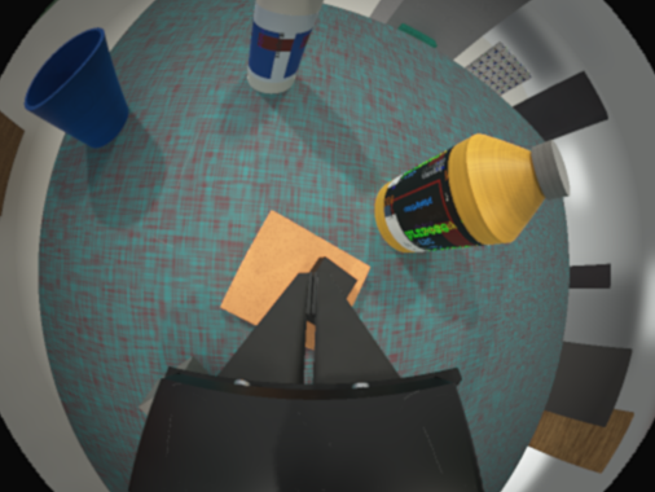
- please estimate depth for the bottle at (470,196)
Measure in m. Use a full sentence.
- The depth of the bottle at (470,196) is 0.1 m.
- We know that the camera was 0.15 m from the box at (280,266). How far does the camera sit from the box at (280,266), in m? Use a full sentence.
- The box at (280,266) is at a depth of 0.15 m.
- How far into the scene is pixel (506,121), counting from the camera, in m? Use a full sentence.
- Measured from the camera, pixel (506,121) is 0.339 m away.
